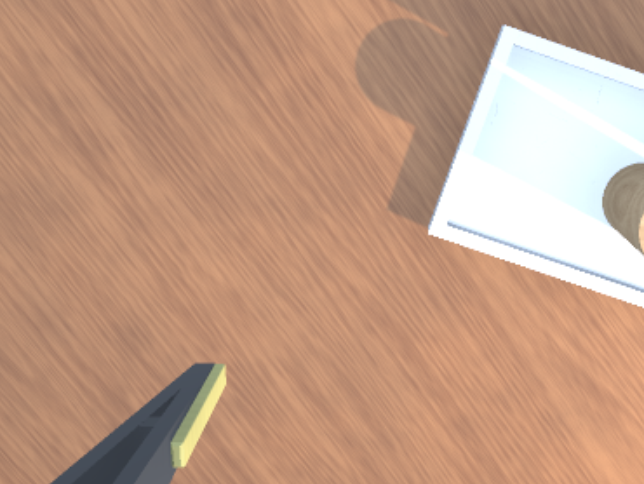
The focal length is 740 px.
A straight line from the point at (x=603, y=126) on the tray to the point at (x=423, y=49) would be 11 centimetres long.
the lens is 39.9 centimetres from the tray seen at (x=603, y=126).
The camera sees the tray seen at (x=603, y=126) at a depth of 39.9 centimetres.
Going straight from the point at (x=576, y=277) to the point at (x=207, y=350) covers 22.7 centimetres.
